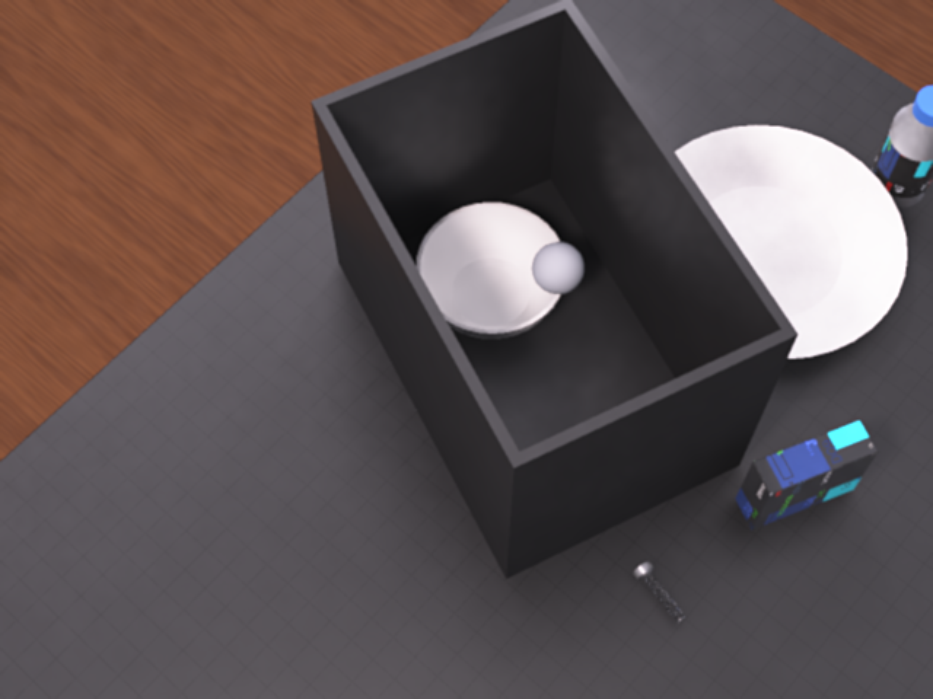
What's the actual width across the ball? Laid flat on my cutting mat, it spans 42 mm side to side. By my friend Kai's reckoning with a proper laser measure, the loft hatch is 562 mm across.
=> 42 mm.
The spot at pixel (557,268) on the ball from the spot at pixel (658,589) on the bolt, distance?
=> 270 mm.
